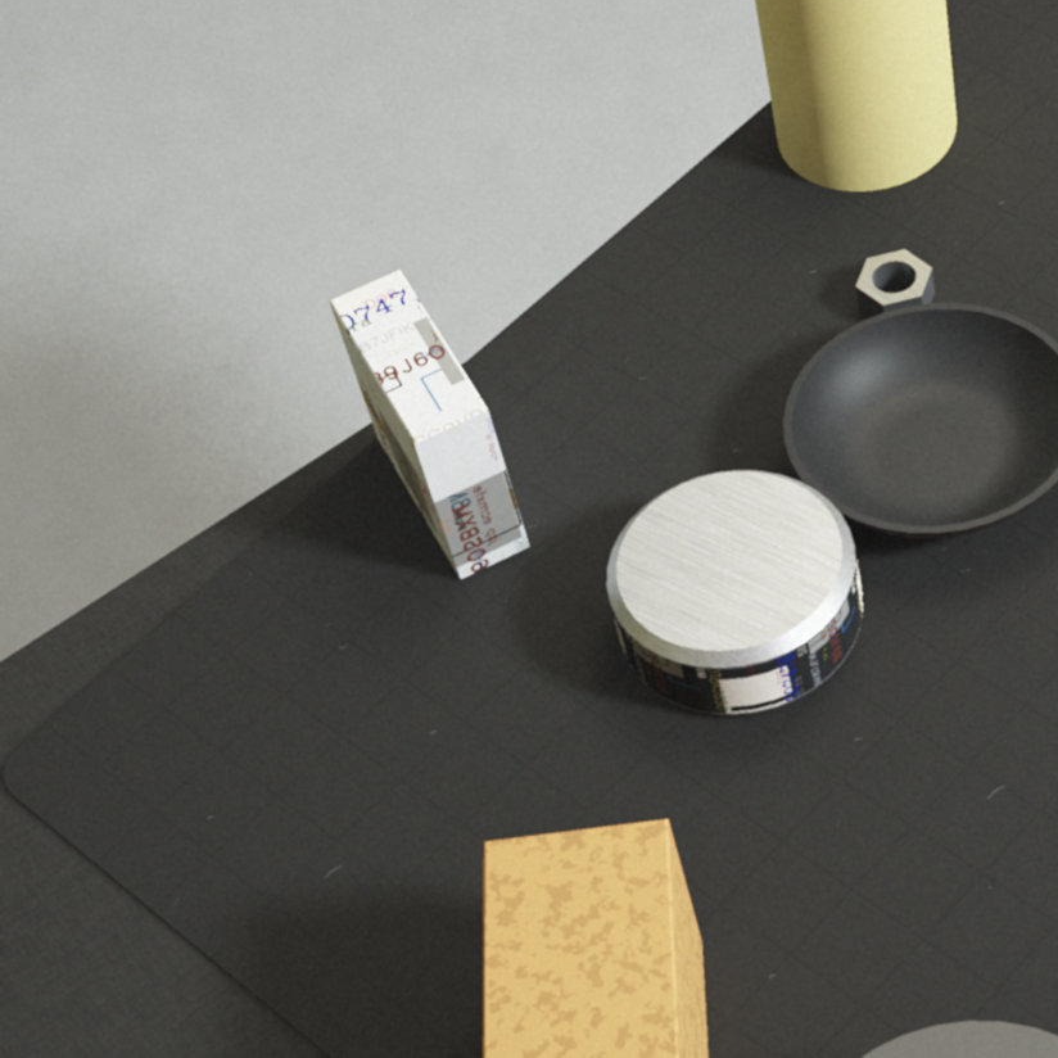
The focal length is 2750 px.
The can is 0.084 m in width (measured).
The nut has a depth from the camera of 1.053 m.
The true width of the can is 0.084 m.
